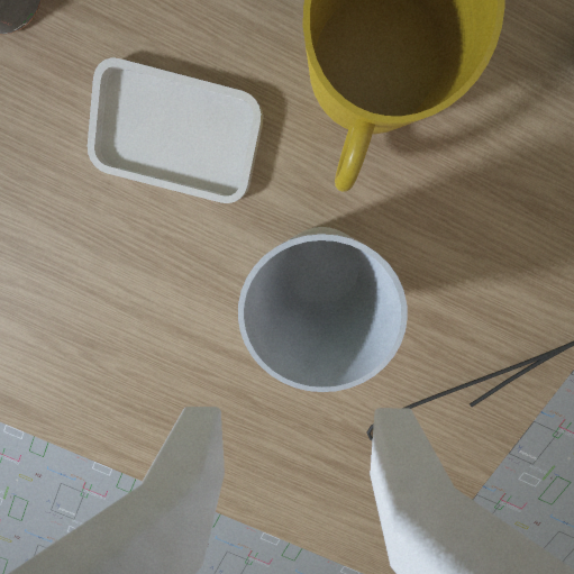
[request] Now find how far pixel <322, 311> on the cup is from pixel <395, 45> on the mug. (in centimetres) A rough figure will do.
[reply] 18
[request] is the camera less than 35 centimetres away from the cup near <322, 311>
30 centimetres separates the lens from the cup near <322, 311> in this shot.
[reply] yes
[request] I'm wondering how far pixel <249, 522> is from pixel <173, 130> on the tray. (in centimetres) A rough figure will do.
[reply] 35
